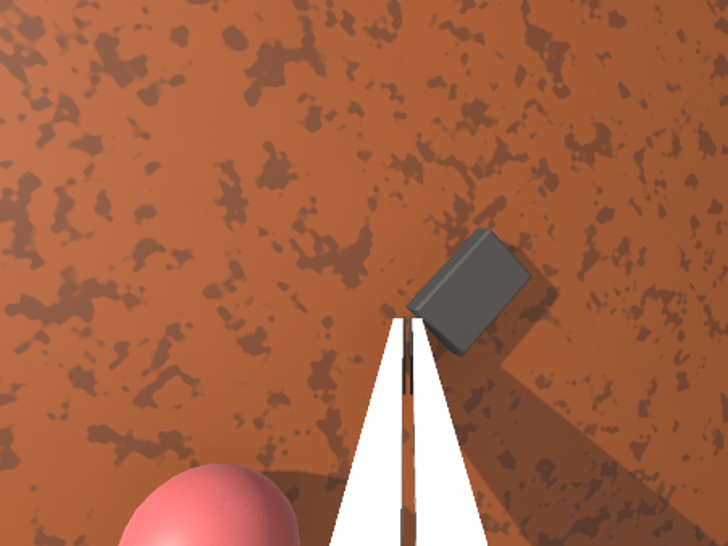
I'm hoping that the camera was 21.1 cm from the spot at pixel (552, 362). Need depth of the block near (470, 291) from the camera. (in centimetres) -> 15.8cm
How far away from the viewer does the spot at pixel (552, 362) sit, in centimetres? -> 17.8cm
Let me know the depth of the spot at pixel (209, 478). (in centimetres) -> 12.9cm
